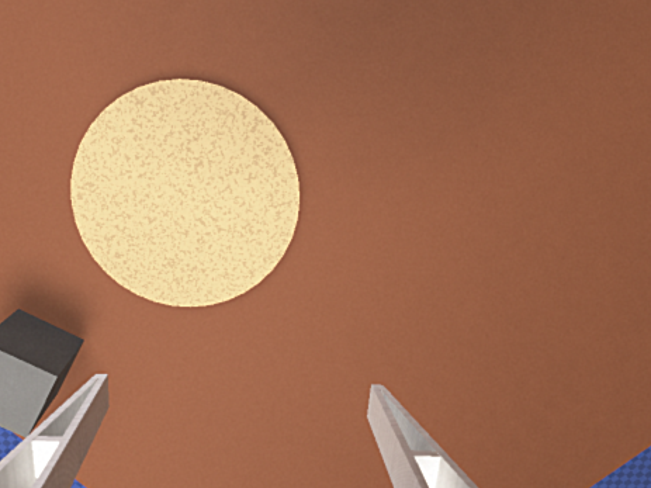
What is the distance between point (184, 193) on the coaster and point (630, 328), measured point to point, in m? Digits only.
0.234
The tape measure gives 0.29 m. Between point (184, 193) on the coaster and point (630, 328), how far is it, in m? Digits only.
0.29
